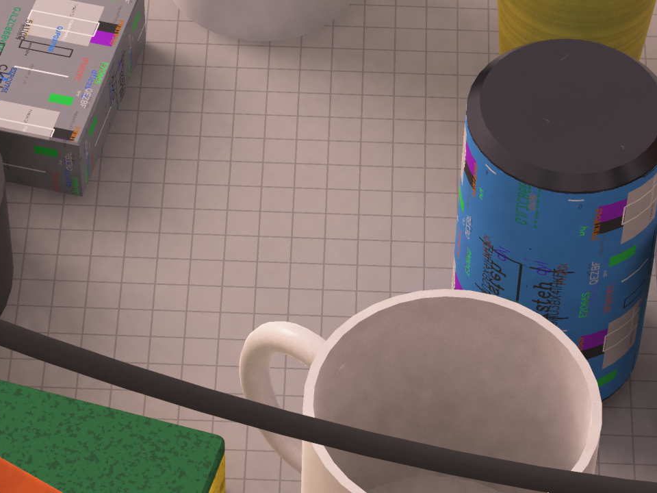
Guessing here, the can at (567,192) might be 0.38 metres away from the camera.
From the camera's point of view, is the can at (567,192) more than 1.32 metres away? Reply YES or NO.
NO.
